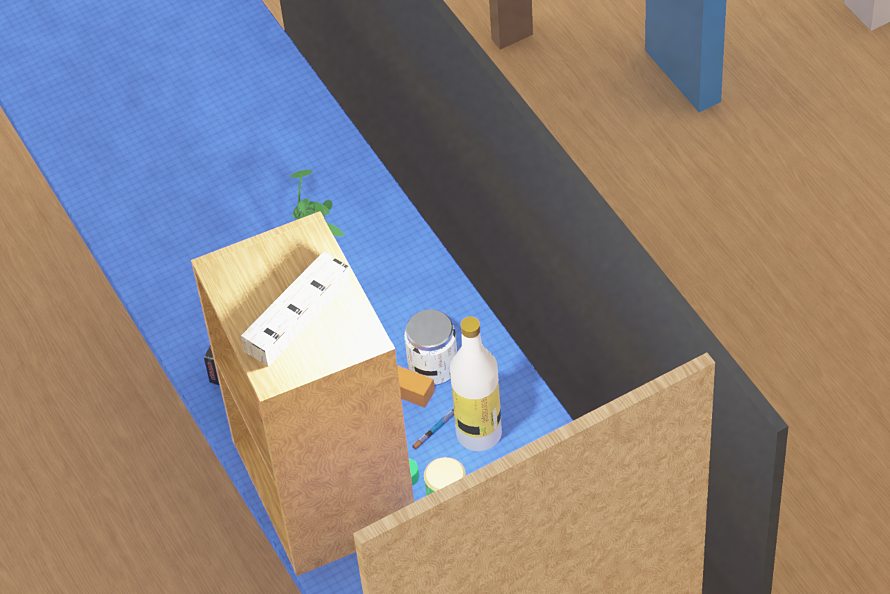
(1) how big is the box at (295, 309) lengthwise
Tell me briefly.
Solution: The span of the box at (295, 309) along its longest direction is 20 cm.
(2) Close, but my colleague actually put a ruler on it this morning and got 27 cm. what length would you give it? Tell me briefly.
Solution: The true length of the box at (295, 309), not its pixel size, is 27 cm.
